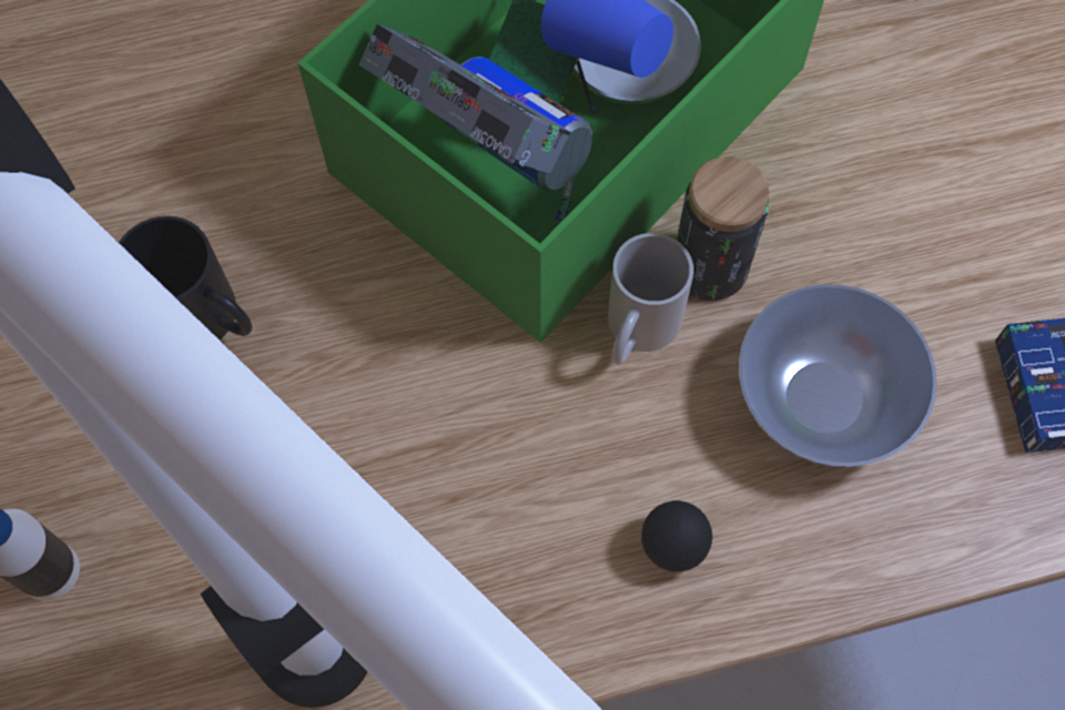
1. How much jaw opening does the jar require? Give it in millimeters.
approximately 65 millimetres
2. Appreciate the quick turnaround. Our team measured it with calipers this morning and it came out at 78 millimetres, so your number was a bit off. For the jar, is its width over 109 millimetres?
no
